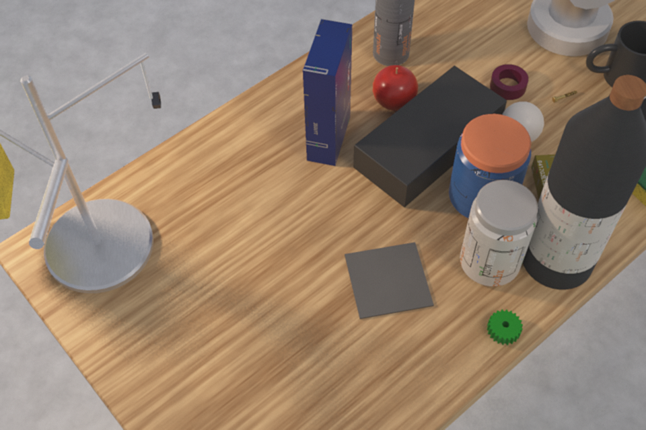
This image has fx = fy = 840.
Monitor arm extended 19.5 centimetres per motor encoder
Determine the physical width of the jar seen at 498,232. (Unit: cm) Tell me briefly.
The true width of the jar seen at 498,232 is 7.1 centimetres.

